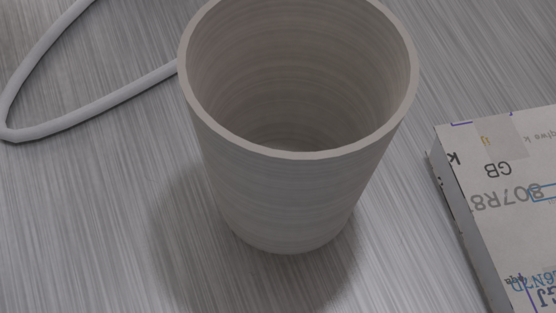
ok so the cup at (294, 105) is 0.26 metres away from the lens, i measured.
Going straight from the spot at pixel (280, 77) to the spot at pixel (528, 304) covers 0.1 metres.
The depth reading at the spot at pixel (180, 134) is 0.275 metres.
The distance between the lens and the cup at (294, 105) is 0.26 metres.
